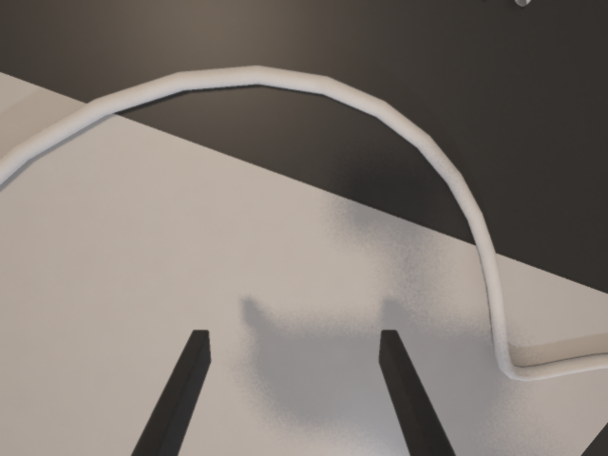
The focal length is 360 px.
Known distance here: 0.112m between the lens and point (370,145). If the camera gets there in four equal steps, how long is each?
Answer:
0.028m
